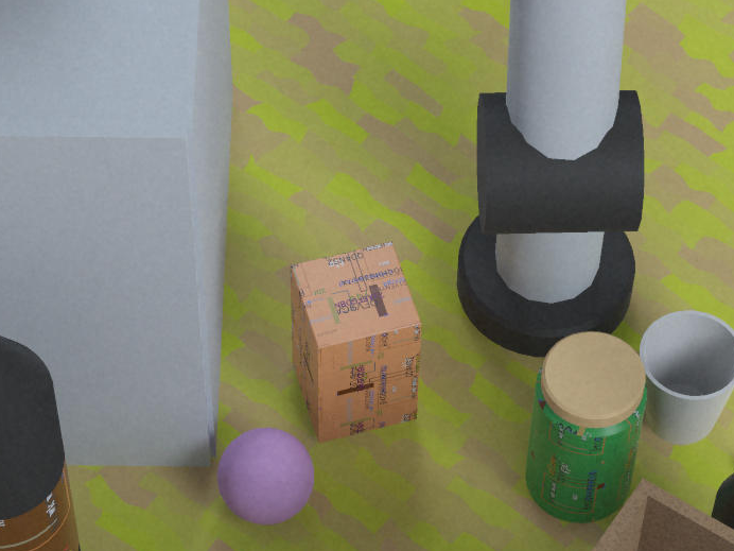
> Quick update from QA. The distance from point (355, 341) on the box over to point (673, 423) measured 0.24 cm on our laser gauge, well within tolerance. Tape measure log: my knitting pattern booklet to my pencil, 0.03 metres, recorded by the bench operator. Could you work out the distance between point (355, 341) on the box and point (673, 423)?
0.24 cm can't be right. It looks like about 0.24 metres.
